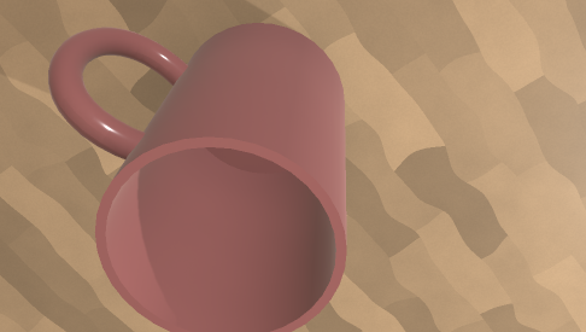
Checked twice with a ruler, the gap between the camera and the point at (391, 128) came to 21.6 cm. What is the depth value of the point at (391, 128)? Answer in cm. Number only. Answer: 21.6
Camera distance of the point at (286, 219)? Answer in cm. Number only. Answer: 19.4
